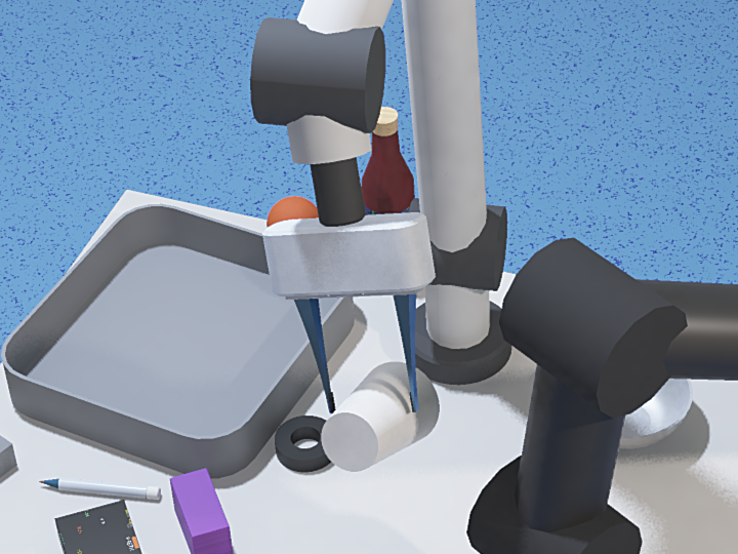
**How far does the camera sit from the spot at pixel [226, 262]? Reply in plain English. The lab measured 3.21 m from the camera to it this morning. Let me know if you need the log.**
Using the given value, 3.21 m.

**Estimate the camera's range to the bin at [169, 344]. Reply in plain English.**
Depth: 3.08 m.

